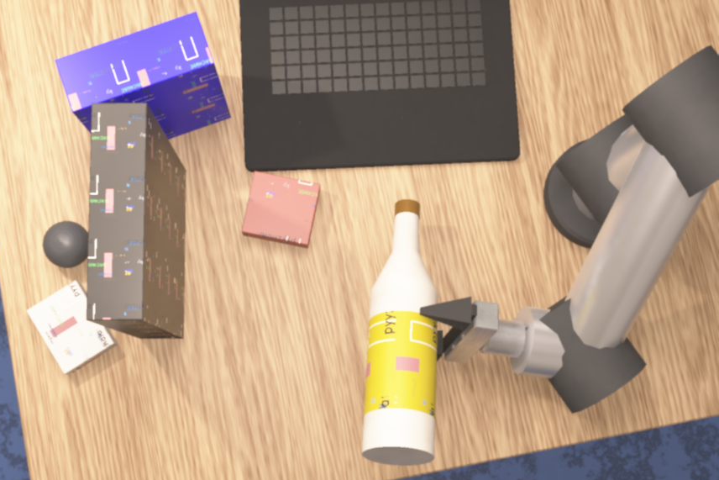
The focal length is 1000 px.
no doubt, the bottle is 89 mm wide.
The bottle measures 89 mm across.
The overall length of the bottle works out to 369 mm.
